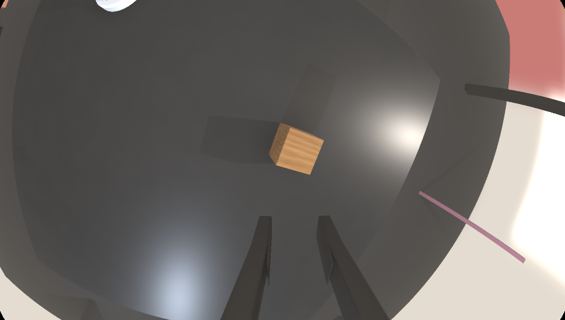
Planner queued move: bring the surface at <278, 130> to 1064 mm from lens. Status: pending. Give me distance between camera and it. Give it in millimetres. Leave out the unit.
272
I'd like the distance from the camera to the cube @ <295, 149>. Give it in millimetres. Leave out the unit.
239
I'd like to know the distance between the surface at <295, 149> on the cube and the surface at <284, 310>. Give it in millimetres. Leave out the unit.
448
